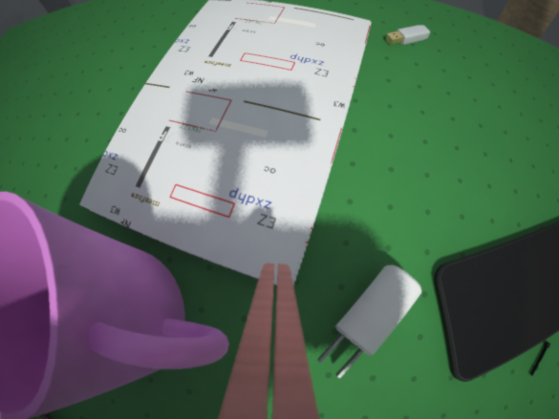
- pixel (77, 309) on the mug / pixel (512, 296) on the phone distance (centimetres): 21.3
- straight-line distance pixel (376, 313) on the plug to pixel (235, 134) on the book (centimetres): 12.6
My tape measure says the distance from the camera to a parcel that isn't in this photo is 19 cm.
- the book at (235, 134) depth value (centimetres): 17.6
